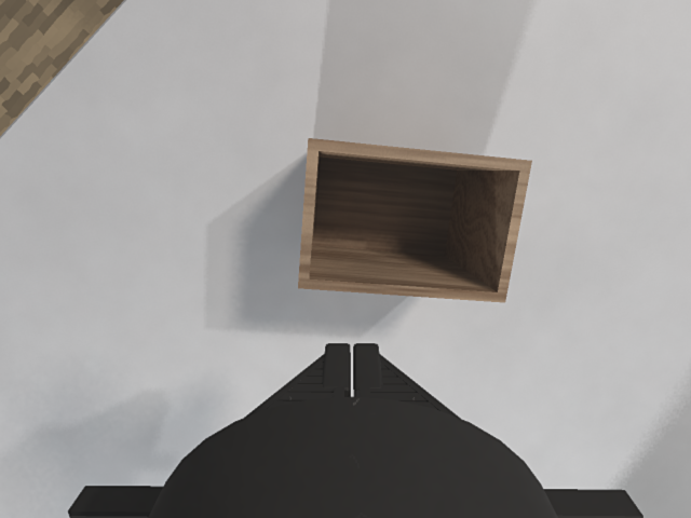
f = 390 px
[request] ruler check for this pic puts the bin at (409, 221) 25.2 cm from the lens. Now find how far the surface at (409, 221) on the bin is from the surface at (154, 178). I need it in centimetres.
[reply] I get 15.9 cm.
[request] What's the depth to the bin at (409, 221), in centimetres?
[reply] That's given as 25.2 cm.
